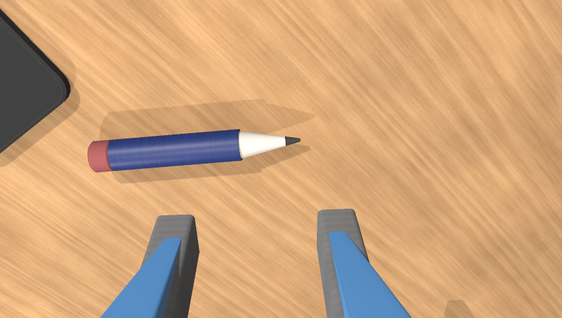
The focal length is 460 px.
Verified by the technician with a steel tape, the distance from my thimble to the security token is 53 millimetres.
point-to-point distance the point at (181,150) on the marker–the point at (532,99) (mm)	191
